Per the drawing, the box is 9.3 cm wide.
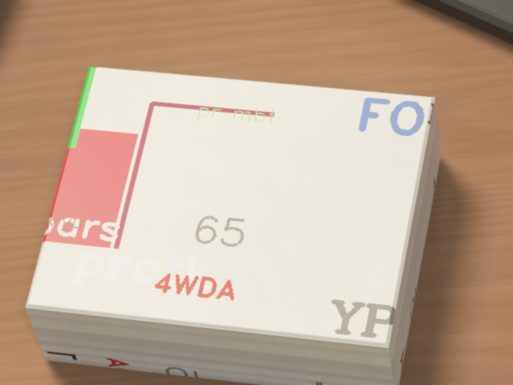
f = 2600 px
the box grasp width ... 9.3 cm
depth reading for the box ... 63.6 cm
